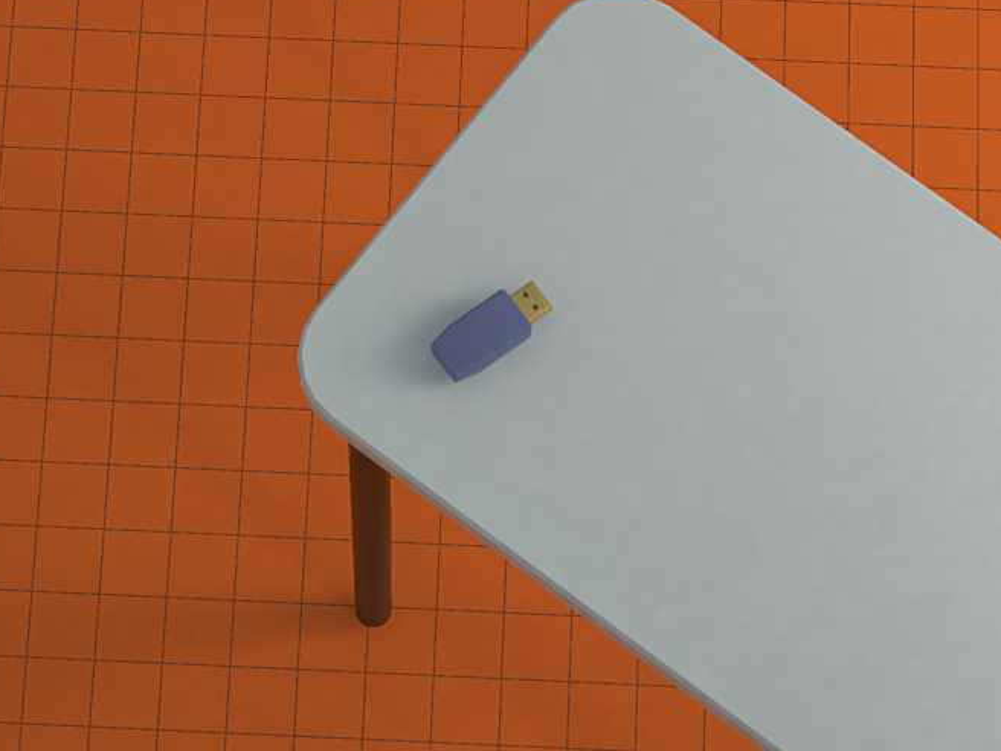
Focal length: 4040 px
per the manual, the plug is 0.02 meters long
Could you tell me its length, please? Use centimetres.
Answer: The span of the plug along its longest direction is 2 centimeters.
